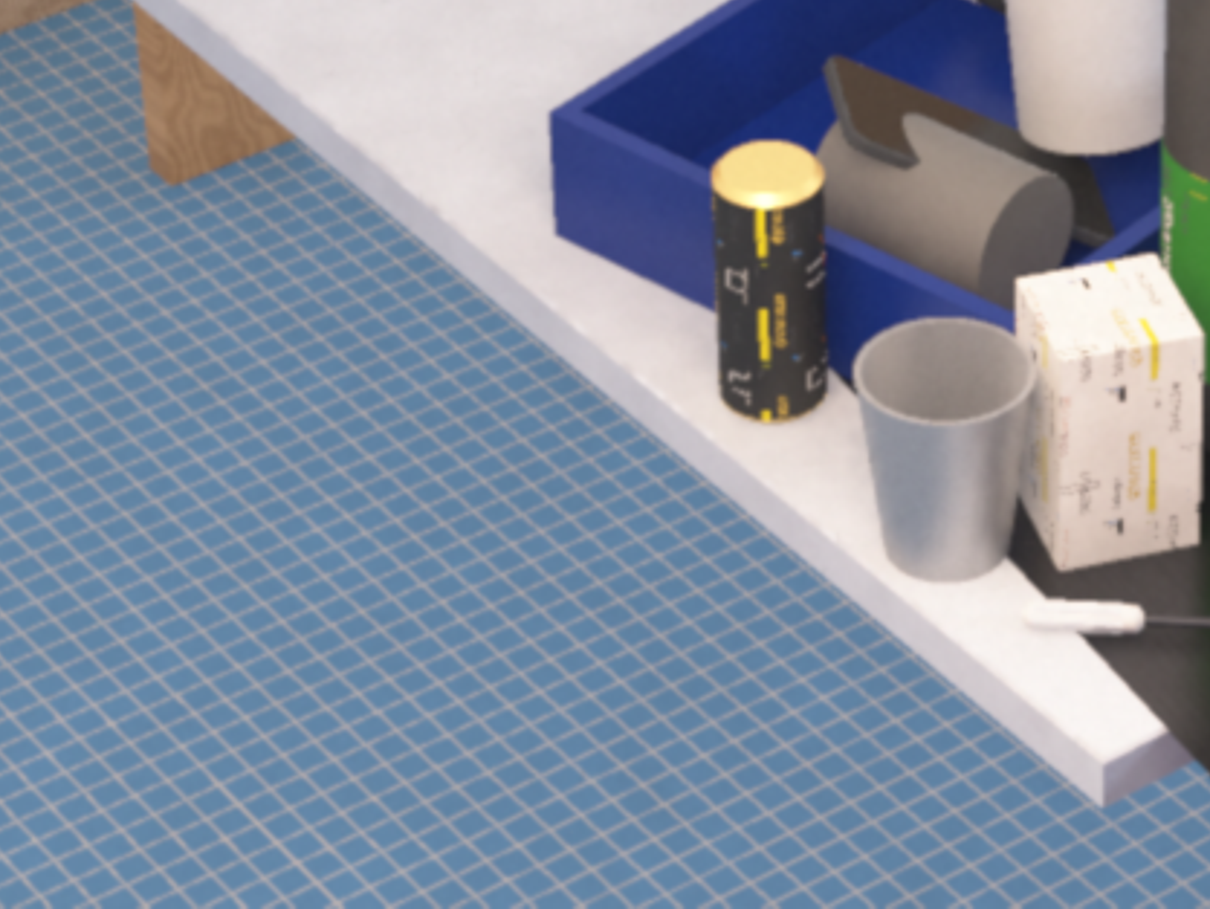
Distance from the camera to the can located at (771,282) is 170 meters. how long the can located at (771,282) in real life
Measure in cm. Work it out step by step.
170 meters can't be right, so I'll go by the picture.
Distance from the camera ≈ 259.2 cm
Endpoints: (767, 143), (773, 420)
Size in pixels = √((773 - 767)² + (420 - 143)²) = 277 px
Focal length ≈ 5420 px
Actual size = distance from the camera · size in pixels / focal length = 259.2 · 277 / 5420 = 13.2 cm
